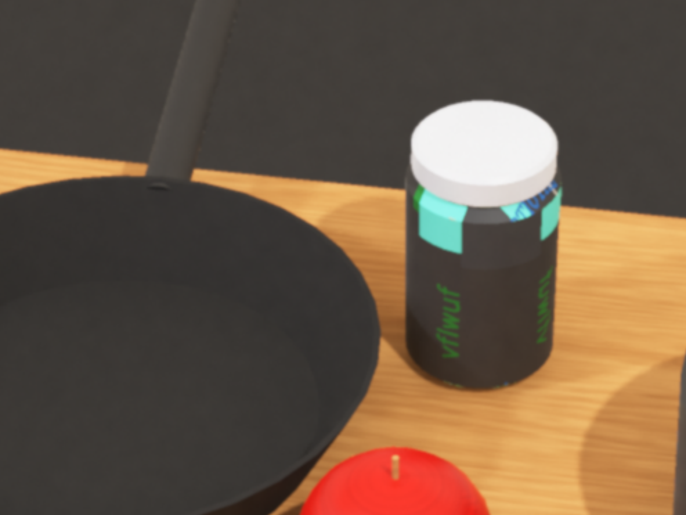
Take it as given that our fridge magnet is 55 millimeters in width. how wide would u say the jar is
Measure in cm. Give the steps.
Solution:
Depth ≈ 99.8 cm
Opposite edges: (405, 245), (558, 245)
Span in pixels = 558 − 405 = 153 px
Focal length ≈ 2340 px
Real span = depth × span in pixels / focal length = 99.8 × 153 / 2340 = 6.5 cm
